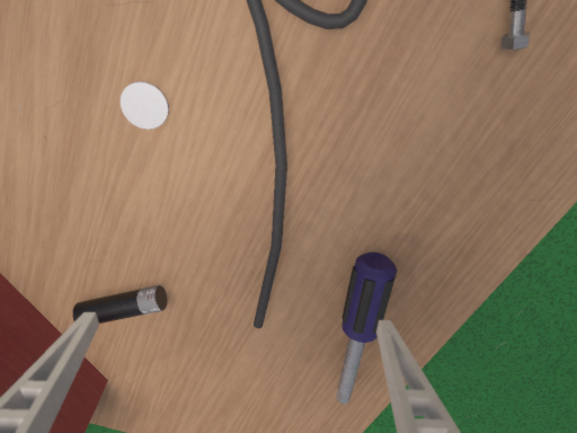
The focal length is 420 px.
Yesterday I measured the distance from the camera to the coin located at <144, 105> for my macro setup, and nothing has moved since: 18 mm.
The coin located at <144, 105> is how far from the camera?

It looks closer to 18.2 centimeters, so I'd double-check that 18 mm.

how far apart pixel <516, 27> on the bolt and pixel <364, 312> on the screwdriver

Roughly 14.2 centimeters

